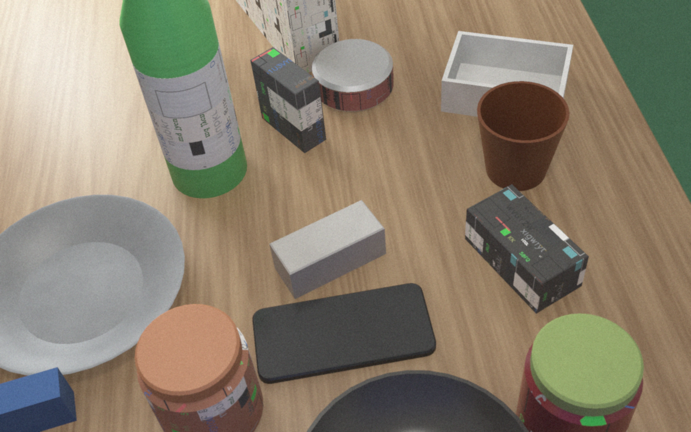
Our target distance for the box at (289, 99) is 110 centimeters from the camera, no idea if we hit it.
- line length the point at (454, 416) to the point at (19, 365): 35 centimeters
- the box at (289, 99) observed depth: 78.9 centimeters
